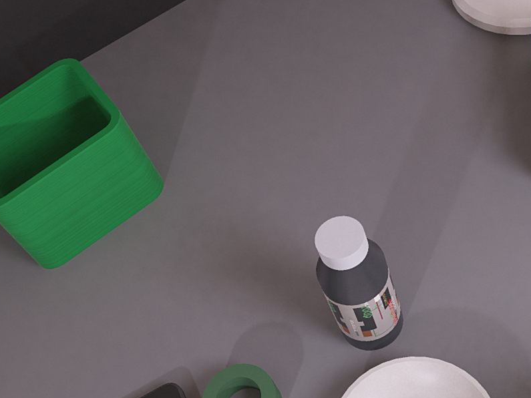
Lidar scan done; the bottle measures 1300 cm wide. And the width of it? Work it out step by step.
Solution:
1300 cm can't be right, so I'll go by the picture.
Depth ≈ 51.2 cm
Edge pixels: (324, 293), (389, 272)
Apparent size = √((389 − 324)² + (293 − 272)²) = 68 px
Focal length ≈ 830 px
True size = depth × apparent size ÷ focal length = 51.2 × 68 ÷ 830 = 4.2 cm
